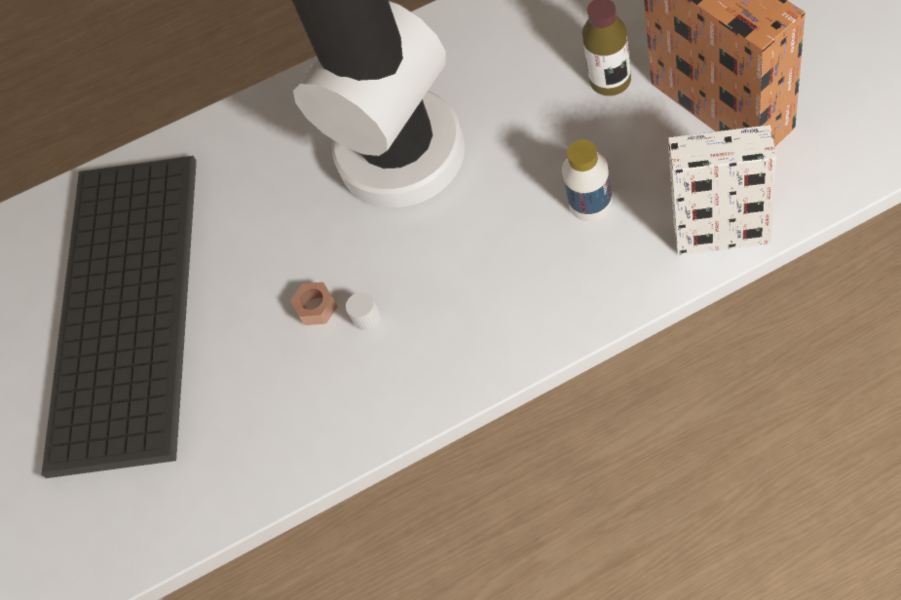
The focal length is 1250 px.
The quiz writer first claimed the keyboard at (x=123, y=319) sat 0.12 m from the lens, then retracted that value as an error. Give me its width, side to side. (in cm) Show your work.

Depth ≈ 129.1 cm
Opposite edges: (61, 313), (185, 321)
Apparent size = sqrt((185 - 61)^2 + (321 - 313)^2) = 124 px
Real size = depth * apparent size / focal length = 129.1 * 124 / 1250 = 12.8 cm
